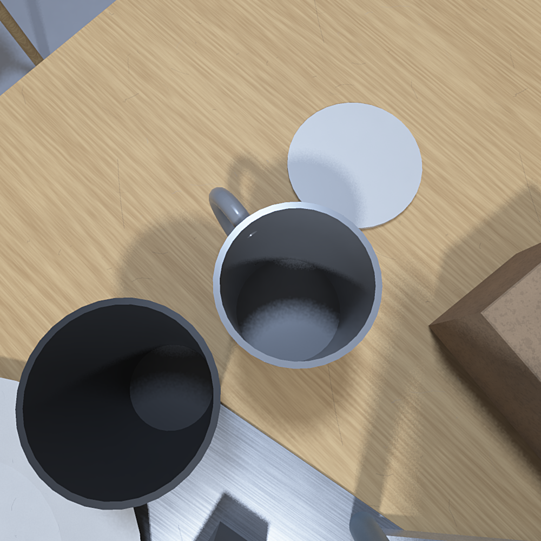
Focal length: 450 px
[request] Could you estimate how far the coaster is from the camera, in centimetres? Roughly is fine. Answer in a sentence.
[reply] Relative to the camera, the coaster sits at a depth of 33 cm.
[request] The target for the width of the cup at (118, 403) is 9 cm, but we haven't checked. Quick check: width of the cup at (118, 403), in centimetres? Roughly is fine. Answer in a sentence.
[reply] The physical width of the cup at (118, 403) comes out to 8 cm.
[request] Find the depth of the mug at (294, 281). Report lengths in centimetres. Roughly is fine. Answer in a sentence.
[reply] Along the camera's viewing axis, the mug at (294, 281) is 31 cm out.
